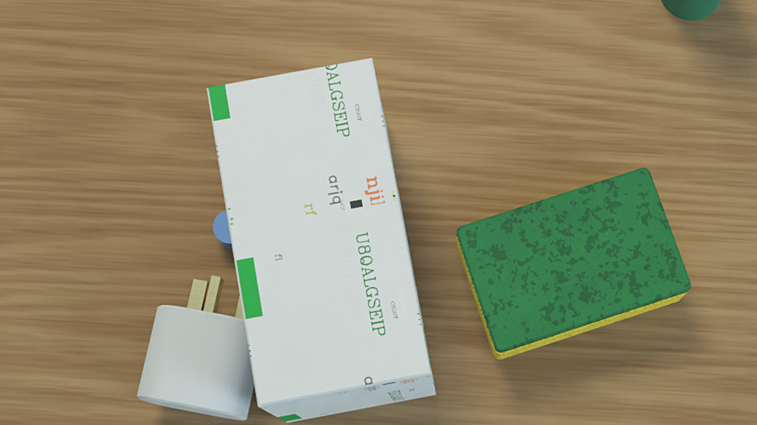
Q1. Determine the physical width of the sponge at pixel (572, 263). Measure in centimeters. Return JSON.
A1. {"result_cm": 6.1}

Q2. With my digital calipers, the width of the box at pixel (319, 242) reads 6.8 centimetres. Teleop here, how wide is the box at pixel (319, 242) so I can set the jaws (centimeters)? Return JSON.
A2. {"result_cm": 6.8}

